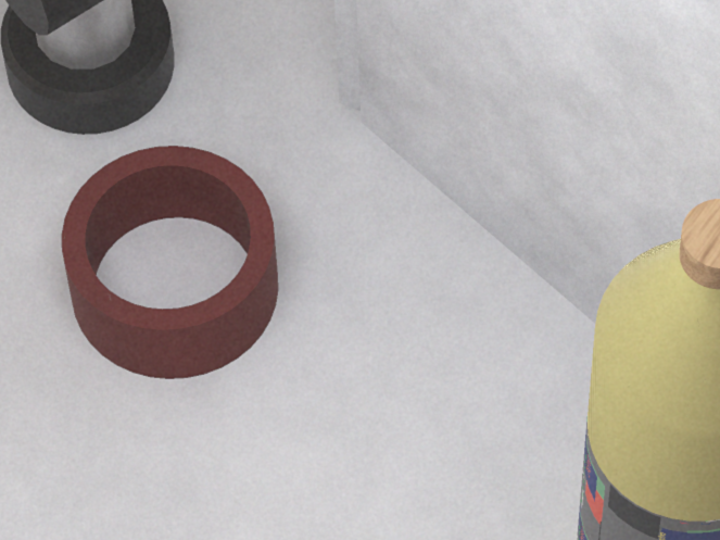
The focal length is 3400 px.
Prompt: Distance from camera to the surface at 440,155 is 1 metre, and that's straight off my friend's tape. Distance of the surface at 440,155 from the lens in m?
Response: 1

